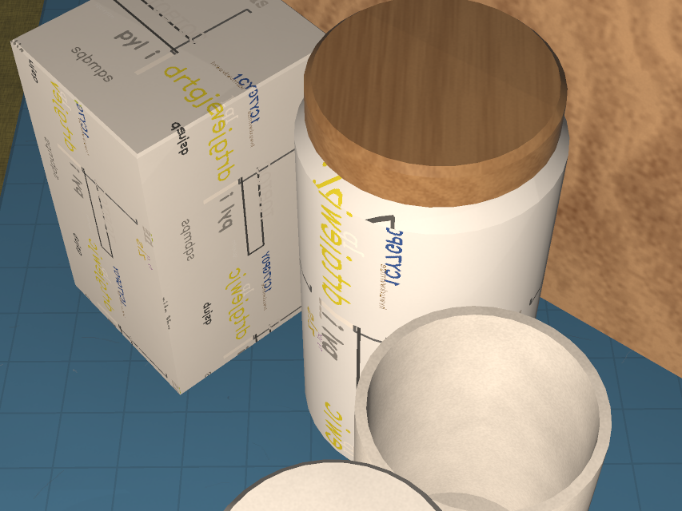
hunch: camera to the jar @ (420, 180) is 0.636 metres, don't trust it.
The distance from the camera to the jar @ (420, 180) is 0.31 metres.
